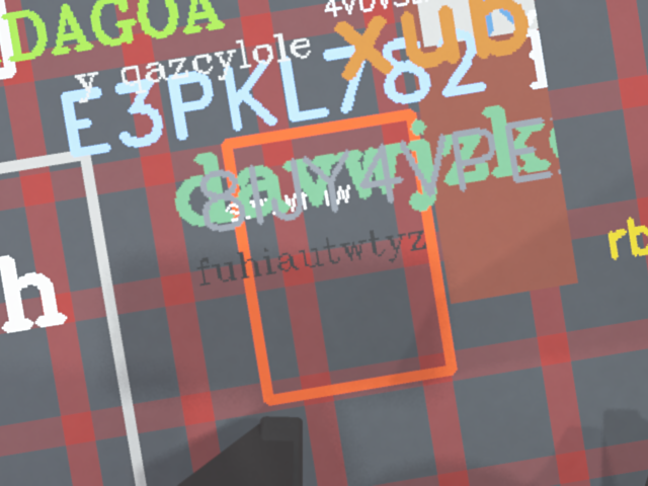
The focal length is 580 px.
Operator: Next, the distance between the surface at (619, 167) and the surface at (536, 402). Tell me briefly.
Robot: Roughly 5.4 centimeters.
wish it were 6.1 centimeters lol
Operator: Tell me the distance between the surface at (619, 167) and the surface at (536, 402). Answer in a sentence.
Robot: My estimate is 5.4 centimeters.
